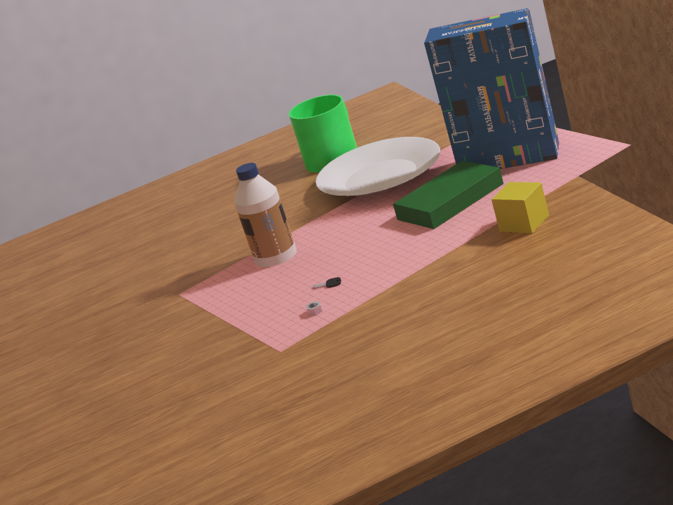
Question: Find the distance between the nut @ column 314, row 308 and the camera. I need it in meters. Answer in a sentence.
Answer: The distance from the camera to the nut @ column 314, row 308 is 1.8m.

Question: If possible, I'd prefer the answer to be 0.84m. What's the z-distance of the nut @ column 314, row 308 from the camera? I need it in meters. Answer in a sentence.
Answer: The distance between the lens and the nut @ column 314, row 308 is 1.8m.

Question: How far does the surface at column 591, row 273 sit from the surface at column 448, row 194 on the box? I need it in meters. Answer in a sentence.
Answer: The surface at column 448, row 194 on the box and the surface at column 591, row 273 are 0.32m apart.

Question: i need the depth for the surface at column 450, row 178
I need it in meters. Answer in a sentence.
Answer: The distance between the lens and the surface at column 450, row 178 is 2m.

